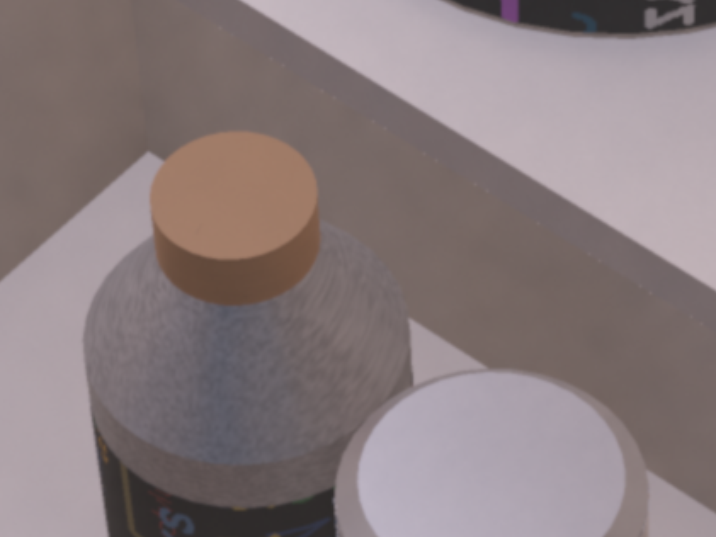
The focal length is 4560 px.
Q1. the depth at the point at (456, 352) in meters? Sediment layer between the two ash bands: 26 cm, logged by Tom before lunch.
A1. 0.955 m

